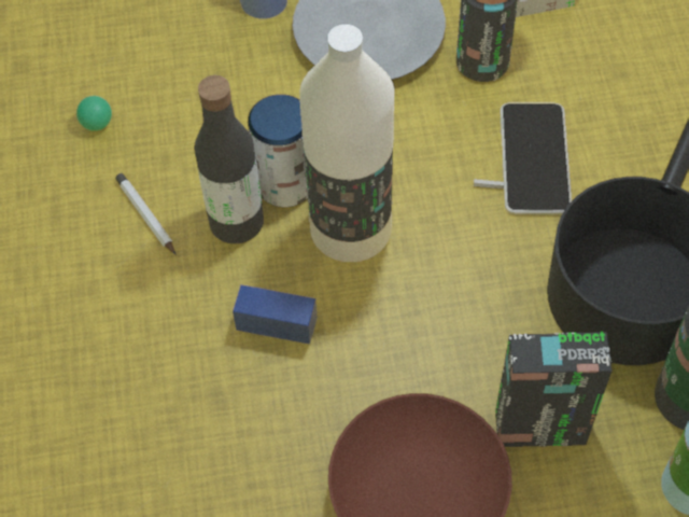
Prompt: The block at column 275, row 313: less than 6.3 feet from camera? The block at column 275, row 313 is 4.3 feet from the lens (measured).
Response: Yes

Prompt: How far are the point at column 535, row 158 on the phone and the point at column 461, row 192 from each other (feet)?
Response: 0.3 feet

